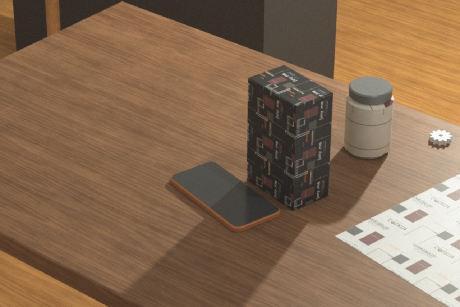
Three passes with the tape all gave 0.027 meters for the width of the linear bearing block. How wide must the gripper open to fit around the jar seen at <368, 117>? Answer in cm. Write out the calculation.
Distance ≈ 204.6 cm
Edges: (345, 116), (392, 118)
Size in pixels = √((392 − 345)² + (118 − 116)²) = 47 px
Focal length ≈ 1470 px
True size = distance × size in pixels / focal length = 204.6 × 47 / 1470 = 6.5 cm
